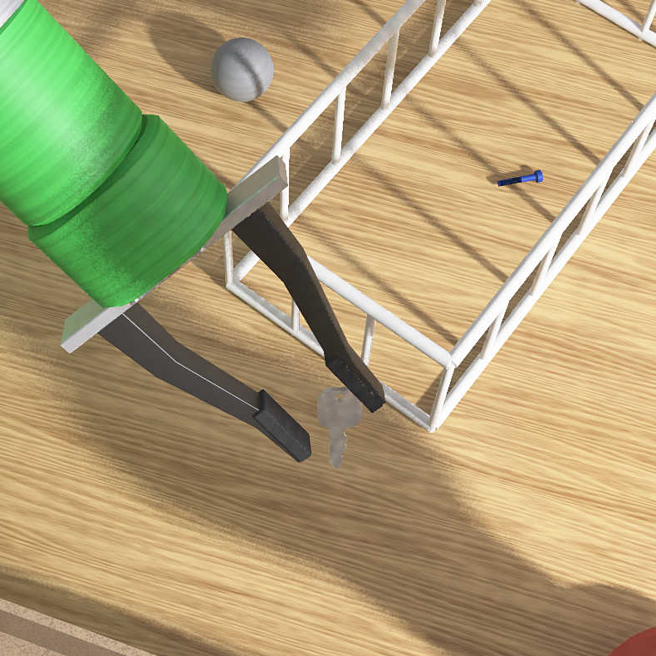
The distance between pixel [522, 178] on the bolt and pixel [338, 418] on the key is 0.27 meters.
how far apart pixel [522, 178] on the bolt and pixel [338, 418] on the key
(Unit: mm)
A straight line from pixel [522, 178] on the bolt to pixel [338, 418] on the key would be 270 millimetres long.
